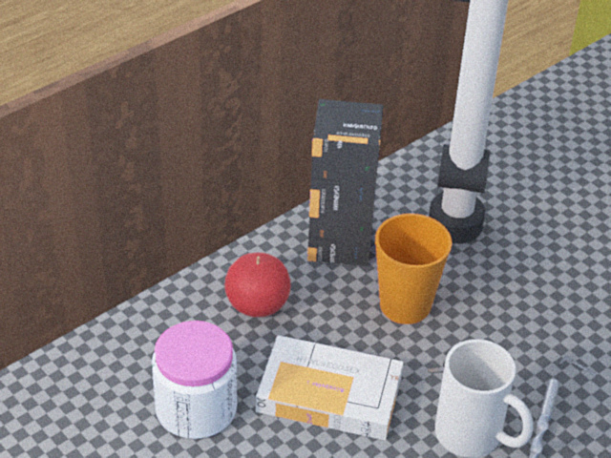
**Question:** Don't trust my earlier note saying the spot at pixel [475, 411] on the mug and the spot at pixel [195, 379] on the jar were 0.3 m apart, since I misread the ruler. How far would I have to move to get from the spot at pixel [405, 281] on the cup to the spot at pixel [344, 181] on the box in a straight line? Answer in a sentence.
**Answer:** A string stretched from the spot at pixel [405, 281] on the cup to the spot at pixel [344, 181] on the box would measure 0.14 m.

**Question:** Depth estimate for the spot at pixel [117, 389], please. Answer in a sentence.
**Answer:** Measured from the camera, the spot at pixel [117, 389] is 1.49 m away.

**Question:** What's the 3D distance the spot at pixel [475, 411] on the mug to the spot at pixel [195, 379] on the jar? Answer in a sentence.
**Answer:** A straight line from the spot at pixel [475, 411] on the mug to the spot at pixel [195, 379] on the jar would be 0.29 m long.

